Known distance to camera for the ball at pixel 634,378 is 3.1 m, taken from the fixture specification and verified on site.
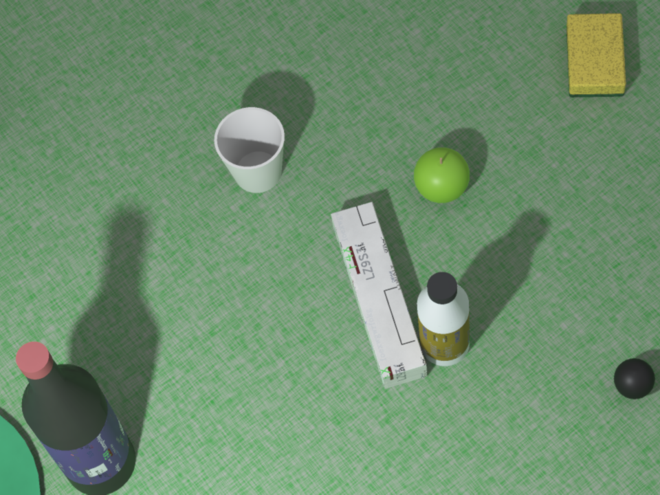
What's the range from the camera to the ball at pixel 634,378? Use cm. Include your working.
Distance ~ 310.0 cm, as given
There's nothing to calculate: the depth is 310.0 cm.
